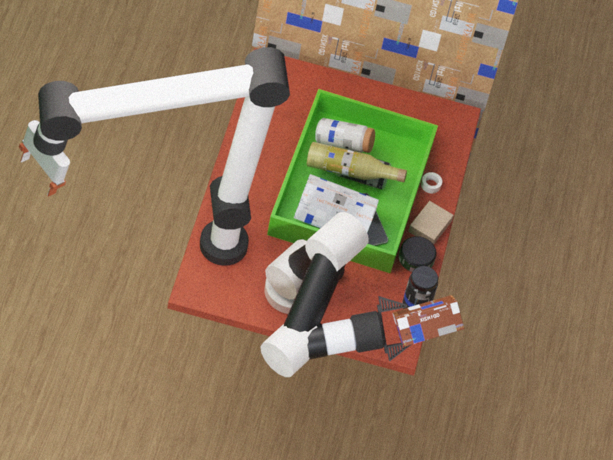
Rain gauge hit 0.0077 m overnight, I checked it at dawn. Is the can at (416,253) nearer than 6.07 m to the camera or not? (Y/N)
Y
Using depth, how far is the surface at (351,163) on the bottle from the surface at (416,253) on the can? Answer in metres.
Somewhere around 0.26 m.
